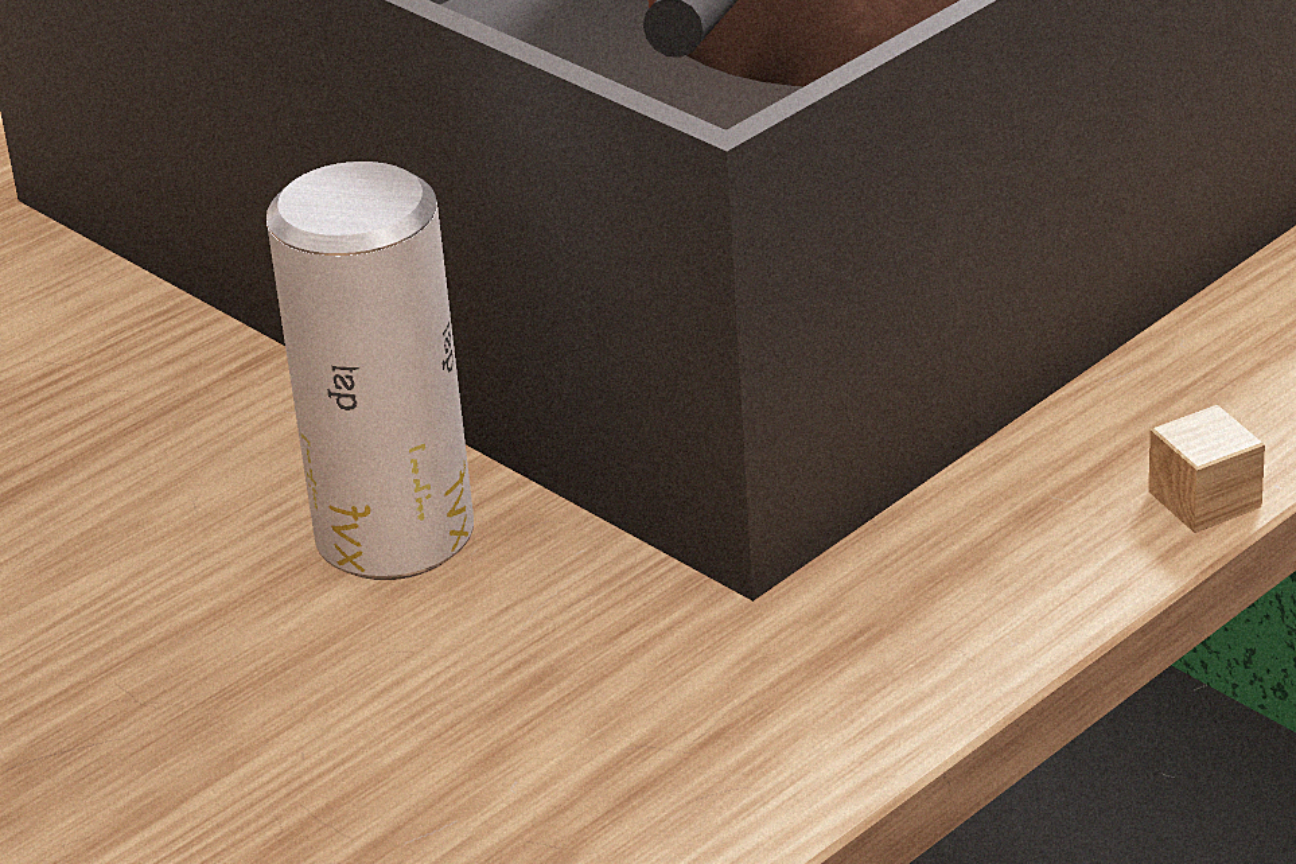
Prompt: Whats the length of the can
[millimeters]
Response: About 140 mm.

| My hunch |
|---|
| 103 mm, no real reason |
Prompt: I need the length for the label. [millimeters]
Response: About 140 mm.

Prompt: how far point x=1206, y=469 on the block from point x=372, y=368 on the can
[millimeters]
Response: About 274 mm.

